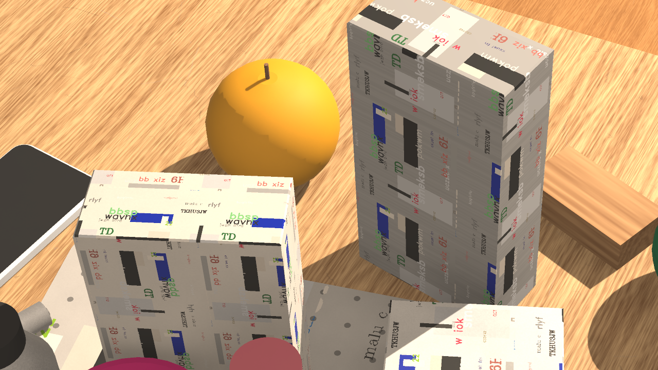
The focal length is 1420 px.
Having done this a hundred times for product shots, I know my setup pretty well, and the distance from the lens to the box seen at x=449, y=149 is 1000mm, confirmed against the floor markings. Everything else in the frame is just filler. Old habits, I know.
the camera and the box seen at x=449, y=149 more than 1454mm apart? No.
